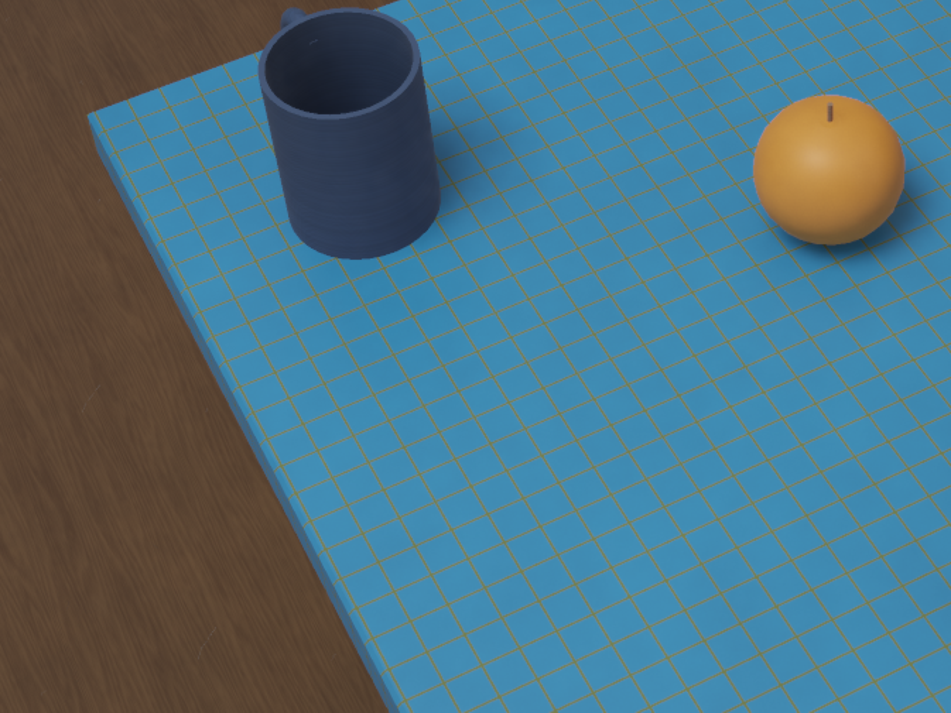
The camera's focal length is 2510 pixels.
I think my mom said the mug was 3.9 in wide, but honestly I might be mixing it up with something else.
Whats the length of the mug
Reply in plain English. Along its longest axis, the mug measures 4.5 in.
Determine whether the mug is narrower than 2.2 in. no
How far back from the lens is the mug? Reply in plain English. The mug is at a depth of 43.5 in.
